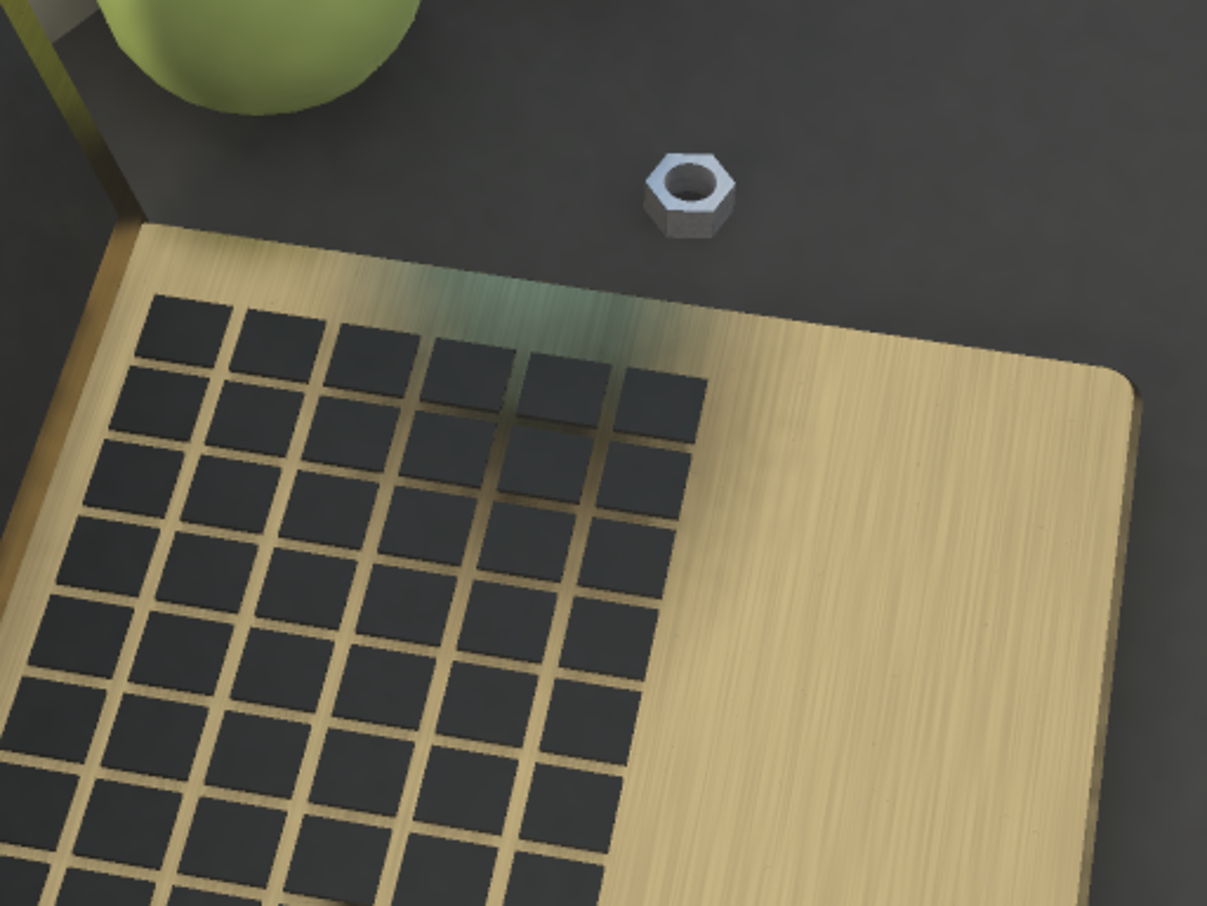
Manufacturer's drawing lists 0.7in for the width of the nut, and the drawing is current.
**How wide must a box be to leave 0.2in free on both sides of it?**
1.1in.

